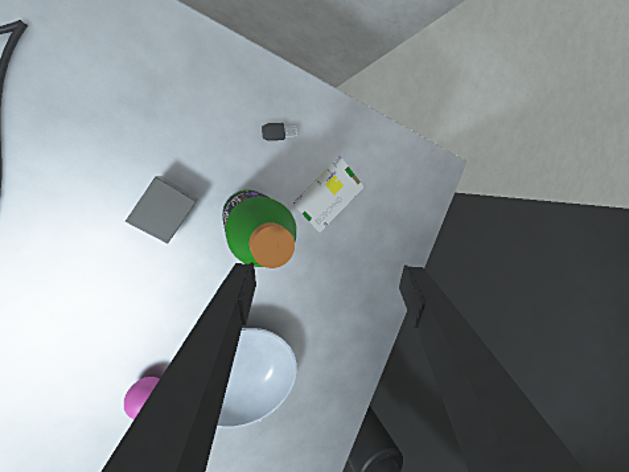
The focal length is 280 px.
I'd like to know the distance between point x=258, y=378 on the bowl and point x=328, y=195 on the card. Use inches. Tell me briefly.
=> 10.4 inches
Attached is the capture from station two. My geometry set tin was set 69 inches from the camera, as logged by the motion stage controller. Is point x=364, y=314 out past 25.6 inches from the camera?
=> no
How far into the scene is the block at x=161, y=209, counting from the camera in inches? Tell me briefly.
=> It's roughly 10.6 inches from the lens.
